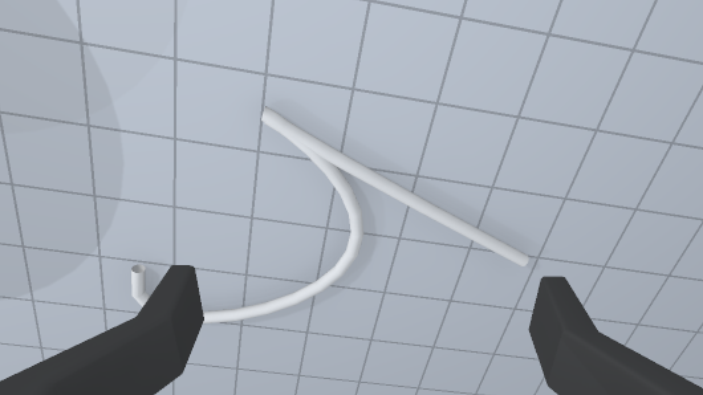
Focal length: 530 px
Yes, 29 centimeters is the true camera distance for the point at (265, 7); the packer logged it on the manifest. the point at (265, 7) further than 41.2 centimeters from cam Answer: no
